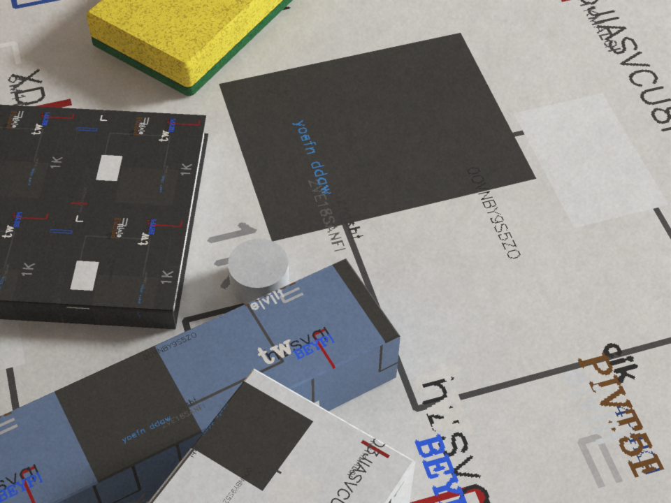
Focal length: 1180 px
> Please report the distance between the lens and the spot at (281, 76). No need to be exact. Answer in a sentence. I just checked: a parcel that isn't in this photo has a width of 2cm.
The depth is 64cm.
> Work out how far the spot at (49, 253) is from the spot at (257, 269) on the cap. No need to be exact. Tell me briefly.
approx 10cm
